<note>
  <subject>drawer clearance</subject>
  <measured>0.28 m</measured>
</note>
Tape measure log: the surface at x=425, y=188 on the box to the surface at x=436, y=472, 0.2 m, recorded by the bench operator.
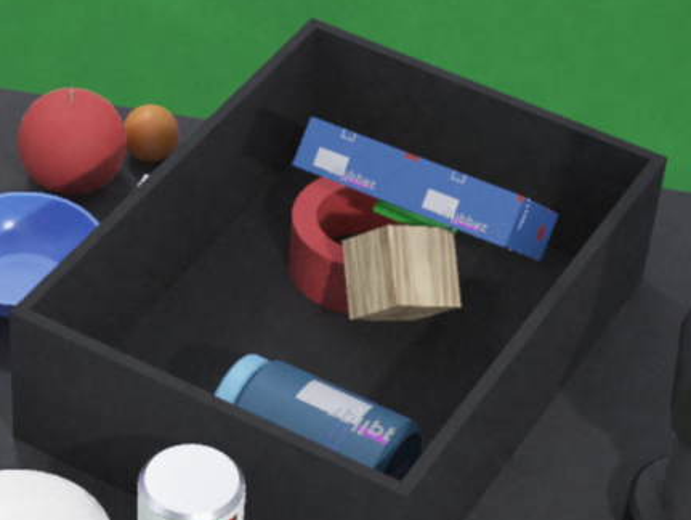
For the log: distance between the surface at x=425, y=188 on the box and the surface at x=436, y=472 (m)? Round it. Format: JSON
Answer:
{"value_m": 0.2}
